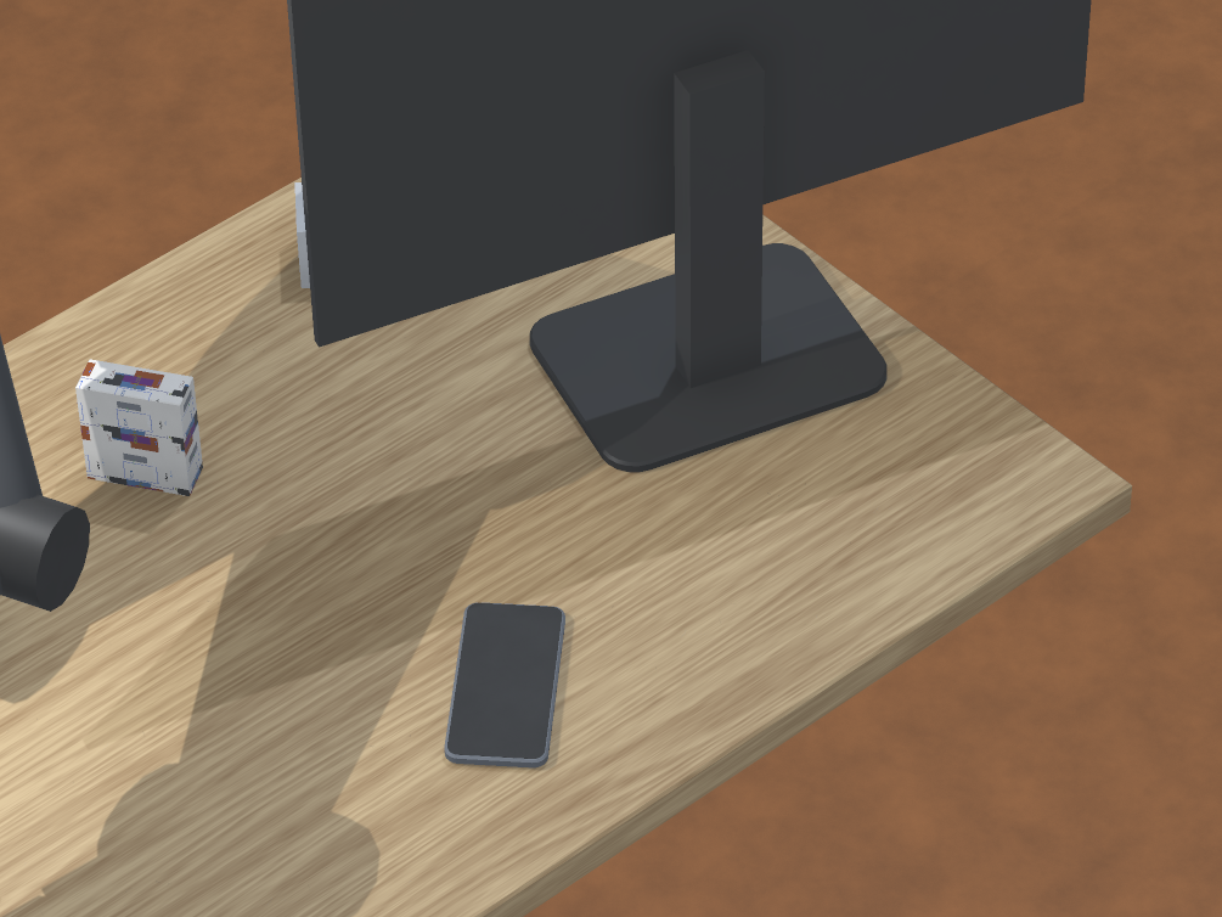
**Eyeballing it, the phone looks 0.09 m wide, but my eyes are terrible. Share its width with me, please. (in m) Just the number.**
0.07

